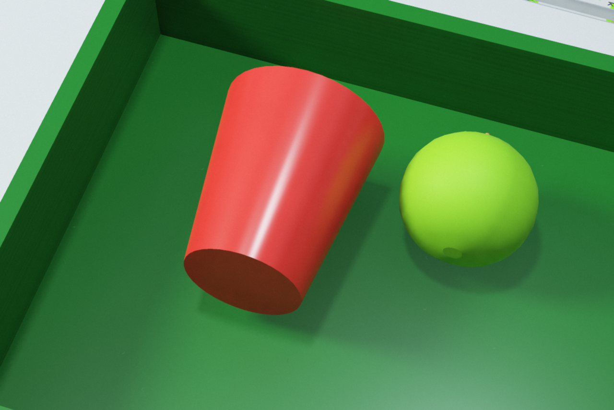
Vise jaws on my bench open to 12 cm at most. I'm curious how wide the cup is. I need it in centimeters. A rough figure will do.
8 cm.
